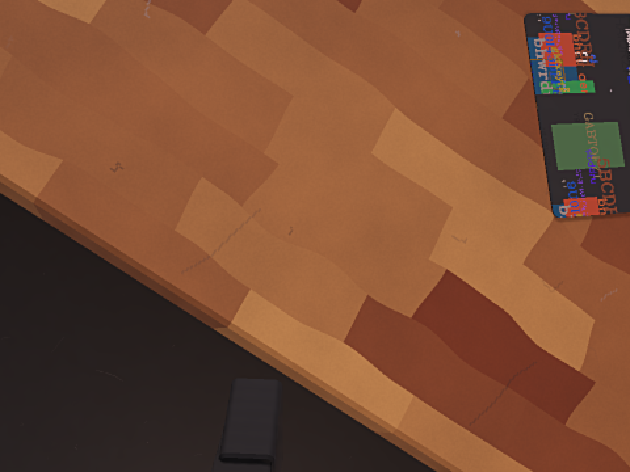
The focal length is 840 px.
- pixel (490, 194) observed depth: 331 mm.
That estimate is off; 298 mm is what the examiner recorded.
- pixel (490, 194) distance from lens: 298 mm.
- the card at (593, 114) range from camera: 314 mm.
